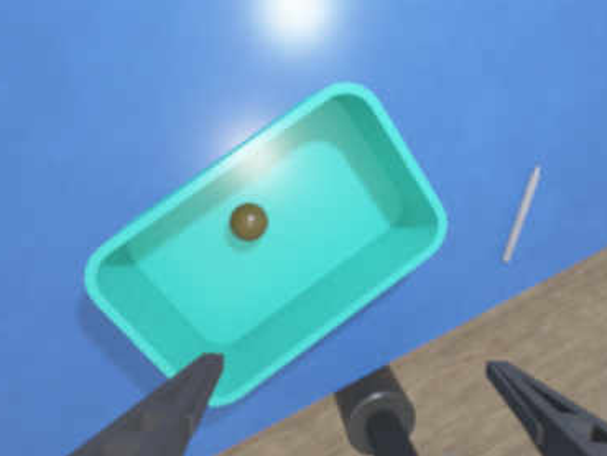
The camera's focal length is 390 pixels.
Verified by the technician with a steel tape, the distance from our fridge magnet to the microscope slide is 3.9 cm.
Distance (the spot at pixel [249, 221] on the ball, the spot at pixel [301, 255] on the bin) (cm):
8.6
